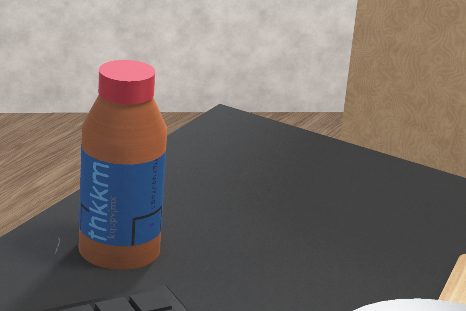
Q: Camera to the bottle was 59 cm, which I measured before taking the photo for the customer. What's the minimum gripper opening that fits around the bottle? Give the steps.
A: Distance = 59.0 cm, as given
Edge pixels: (81, 163), (165, 166)
Span in pixels = sqrt((165 - 81)^2 + (166 - 163)^2) = 84 px
Focal length ≈ 1280 px
Physical span = distance * span in pixels / focal length = 59.0 * 84 / 1280 = 3.9 cm
